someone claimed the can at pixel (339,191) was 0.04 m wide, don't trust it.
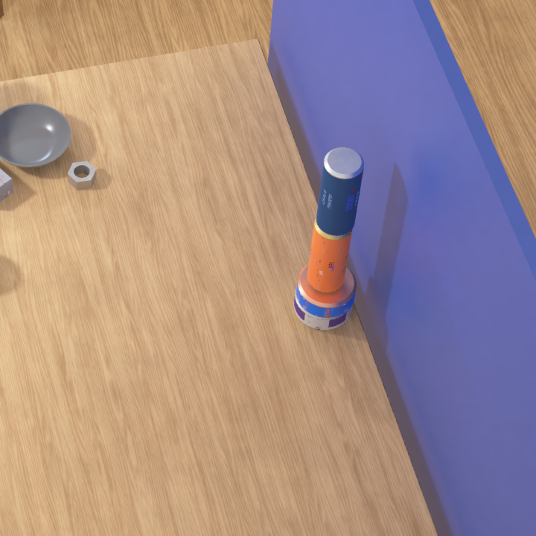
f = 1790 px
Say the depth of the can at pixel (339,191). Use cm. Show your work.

Real span ≈ 5.1 cm
Endpoints: (320, 189), (359, 194)
Apparent span = √((359 - 320)² + (194 - 189)²) = 39 px
Depth = focal length · real span / apparent span = 1790 · 5.1 / 39 = 234.1 cm
